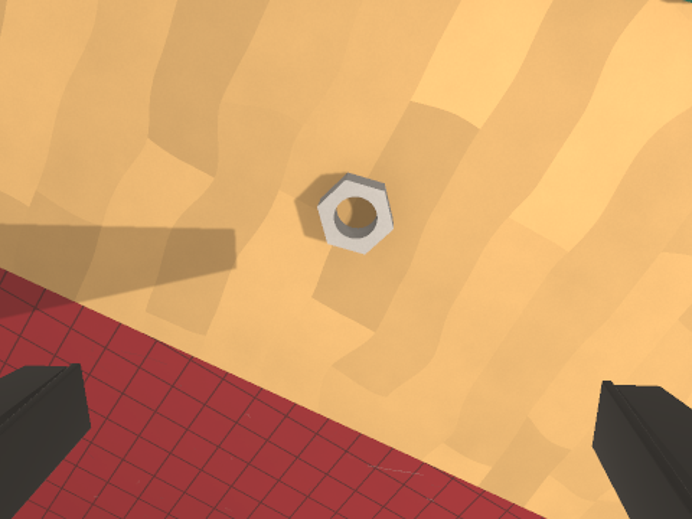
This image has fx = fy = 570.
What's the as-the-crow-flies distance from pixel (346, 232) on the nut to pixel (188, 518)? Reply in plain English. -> 6.8 in or so.
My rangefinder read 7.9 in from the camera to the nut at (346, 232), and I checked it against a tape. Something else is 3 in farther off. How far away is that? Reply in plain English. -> That comes to 10.9 in.
